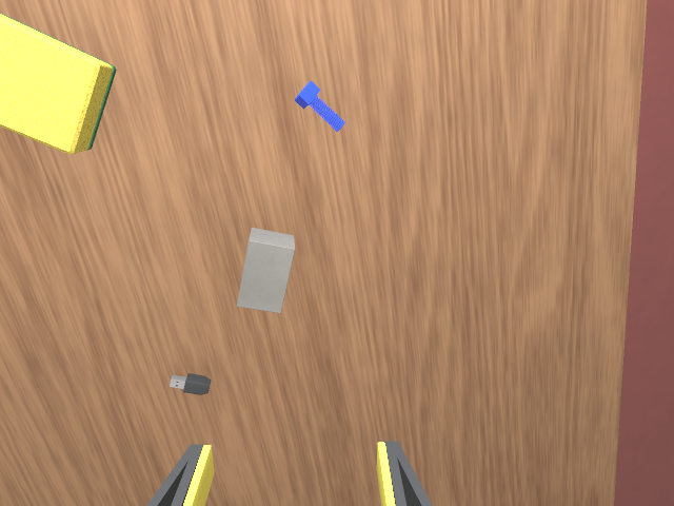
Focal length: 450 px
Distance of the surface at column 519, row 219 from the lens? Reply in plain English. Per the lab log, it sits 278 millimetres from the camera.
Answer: In camera coordinates, the surface at column 519, row 219 has a depth of 278 millimetres.
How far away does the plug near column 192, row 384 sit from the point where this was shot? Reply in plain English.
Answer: The camera is separated from the plug near column 192, row 384 by 276 millimetres.
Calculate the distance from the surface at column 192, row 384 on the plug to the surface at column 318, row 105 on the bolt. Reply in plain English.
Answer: In the real scene, the surface at column 192, row 384 on the plug and the surface at column 318, row 105 on the bolt are separated by 182 millimetres, point to point.
